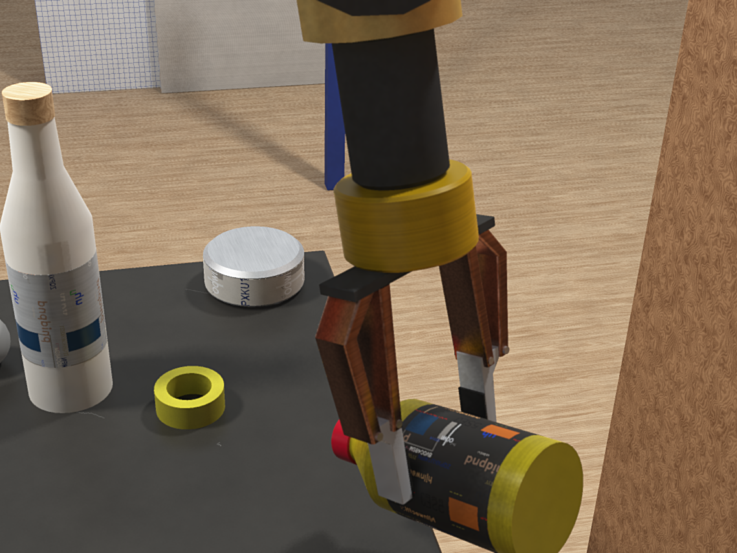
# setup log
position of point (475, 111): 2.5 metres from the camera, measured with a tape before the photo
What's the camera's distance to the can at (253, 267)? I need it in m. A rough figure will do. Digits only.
0.66
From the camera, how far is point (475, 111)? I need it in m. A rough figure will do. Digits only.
2.5
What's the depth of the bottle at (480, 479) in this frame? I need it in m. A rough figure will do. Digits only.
0.41
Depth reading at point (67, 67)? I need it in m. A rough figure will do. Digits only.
2.5
